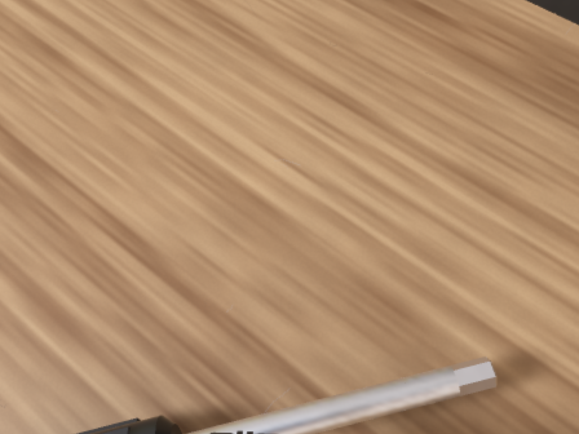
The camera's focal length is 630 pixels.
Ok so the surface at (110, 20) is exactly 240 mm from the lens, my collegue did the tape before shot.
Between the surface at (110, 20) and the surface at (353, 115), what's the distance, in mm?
103 mm

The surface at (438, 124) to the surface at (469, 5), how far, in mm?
50 mm

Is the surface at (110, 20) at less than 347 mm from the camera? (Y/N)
Y

